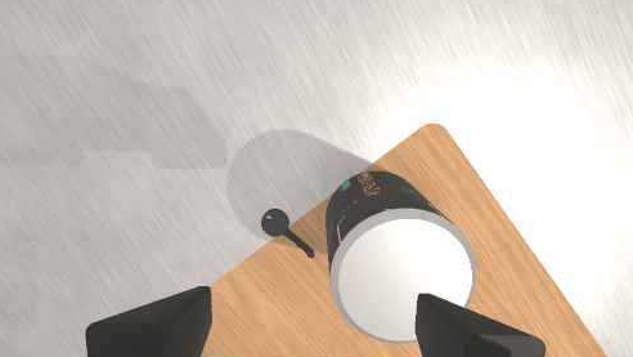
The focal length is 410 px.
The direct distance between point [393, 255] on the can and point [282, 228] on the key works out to 13 centimeters.
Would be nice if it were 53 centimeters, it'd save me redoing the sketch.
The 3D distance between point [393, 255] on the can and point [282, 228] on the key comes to 13 centimeters.
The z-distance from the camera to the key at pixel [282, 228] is 31 centimeters.
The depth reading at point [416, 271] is 20 centimeters.
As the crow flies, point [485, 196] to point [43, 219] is 34 centimeters.
